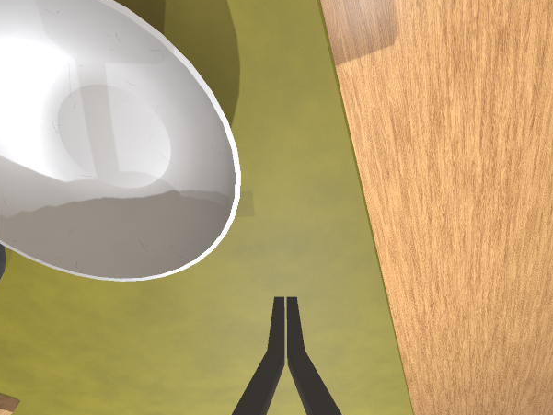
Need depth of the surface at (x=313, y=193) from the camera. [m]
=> 0.237 meters
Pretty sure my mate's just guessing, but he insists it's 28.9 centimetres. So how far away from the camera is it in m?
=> 0.237 meters
